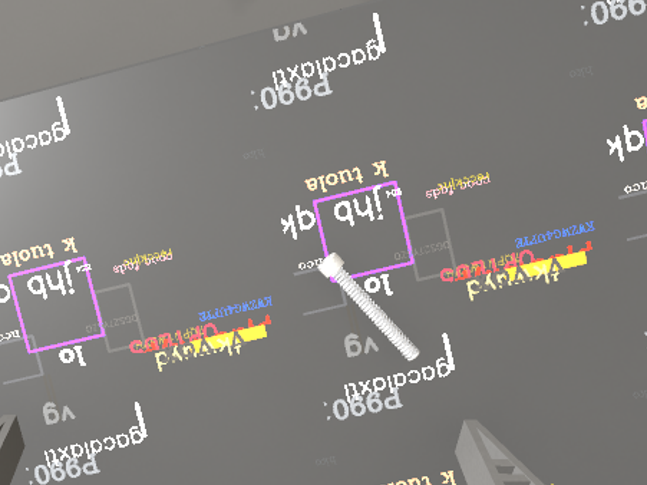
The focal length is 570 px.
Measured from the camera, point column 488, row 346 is 12.2 cm away.
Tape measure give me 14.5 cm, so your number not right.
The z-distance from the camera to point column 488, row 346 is 14.5 cm.
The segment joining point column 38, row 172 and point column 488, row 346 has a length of 11.7 cm.
